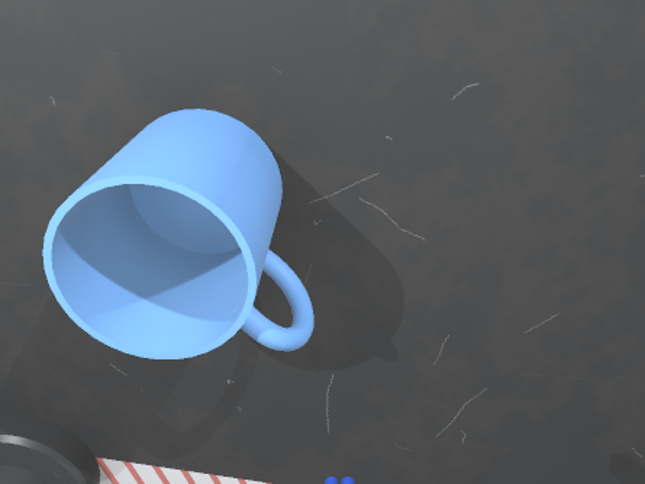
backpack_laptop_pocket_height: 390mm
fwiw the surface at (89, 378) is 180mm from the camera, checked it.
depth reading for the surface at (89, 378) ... 180mm
